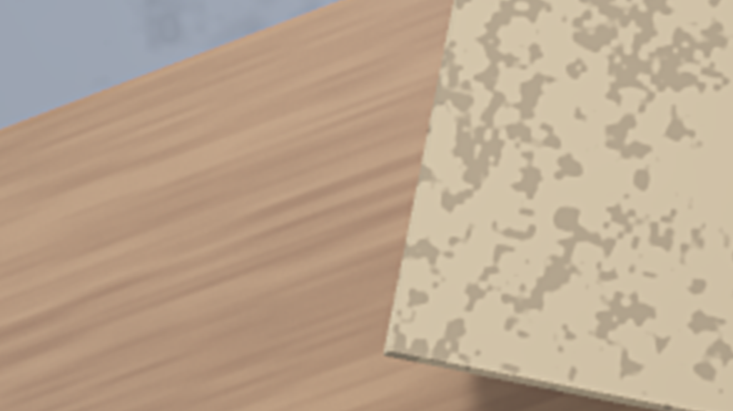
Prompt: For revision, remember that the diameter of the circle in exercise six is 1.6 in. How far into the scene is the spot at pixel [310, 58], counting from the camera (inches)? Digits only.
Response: 9.9

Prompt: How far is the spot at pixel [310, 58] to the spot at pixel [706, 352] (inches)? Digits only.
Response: 5.6

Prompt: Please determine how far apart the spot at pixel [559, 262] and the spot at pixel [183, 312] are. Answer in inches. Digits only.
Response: 5.1

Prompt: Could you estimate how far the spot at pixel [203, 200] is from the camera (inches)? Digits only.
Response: 9.9

